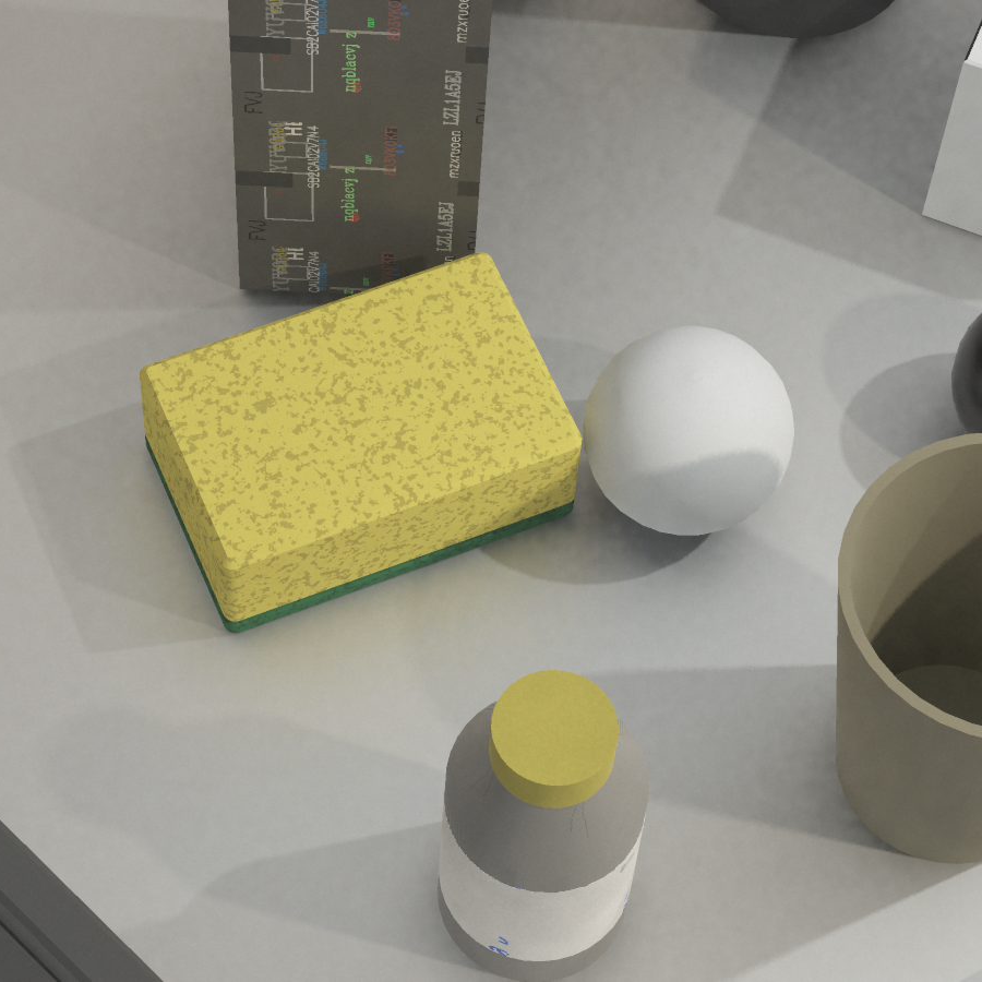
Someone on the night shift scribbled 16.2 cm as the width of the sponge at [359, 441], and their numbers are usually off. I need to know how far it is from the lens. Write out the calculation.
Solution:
Real size ~ 7.6 cm
Edges: (316, 308), (410, 571)
Apparent size = sqrt((410 - 316)**2 + (571 - 308)**2) = 279 px
Focal length ~ 3450 px
Depth = focal length * real size / apparent size = 3450 * 7.6 / 279 = 94.0 cm
